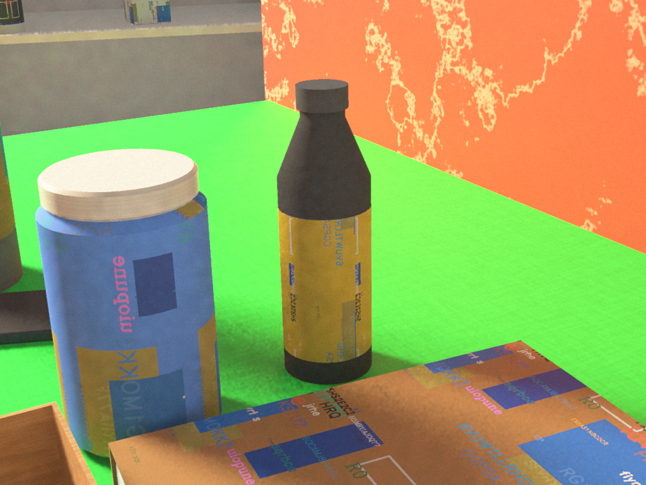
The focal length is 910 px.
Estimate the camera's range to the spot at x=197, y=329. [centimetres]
46.9 cm

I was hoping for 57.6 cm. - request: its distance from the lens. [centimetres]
46.9 cm

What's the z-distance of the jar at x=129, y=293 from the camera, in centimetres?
43.9 cm

